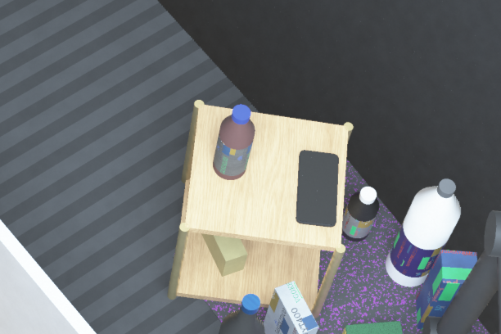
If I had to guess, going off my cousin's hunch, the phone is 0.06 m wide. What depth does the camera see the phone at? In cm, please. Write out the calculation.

Physical size ≈ 6.9 cm
Edge pixels: (297, 187), (337, 189)
Size in the image = √((337 − 297)² + (189 − 187)²) = 40 px
Focal length ≈ 1490 px
Depth = focal length × physical size / size in the image = 1490 × 6.9 / 40 = 257.0 cm
